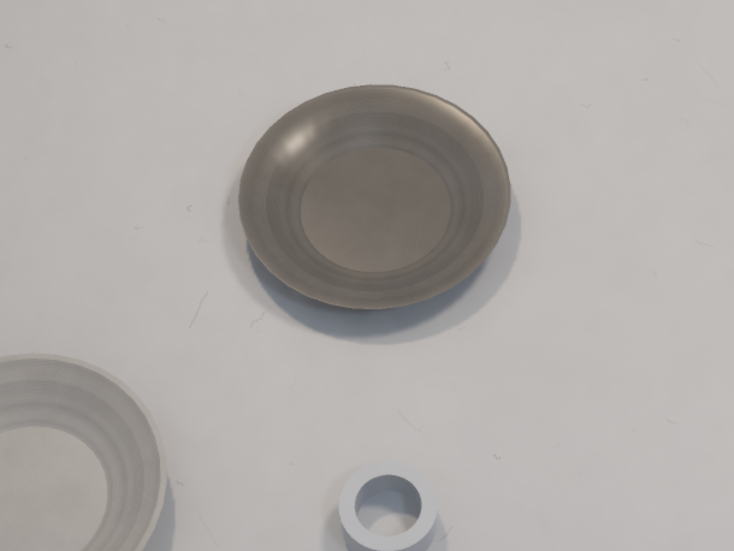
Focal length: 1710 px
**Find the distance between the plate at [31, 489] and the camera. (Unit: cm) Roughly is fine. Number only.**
84

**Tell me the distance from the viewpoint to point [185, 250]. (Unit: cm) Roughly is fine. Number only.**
92

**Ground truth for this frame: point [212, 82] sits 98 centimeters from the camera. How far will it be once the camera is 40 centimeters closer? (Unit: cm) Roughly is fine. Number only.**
58

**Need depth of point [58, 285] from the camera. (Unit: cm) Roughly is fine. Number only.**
91

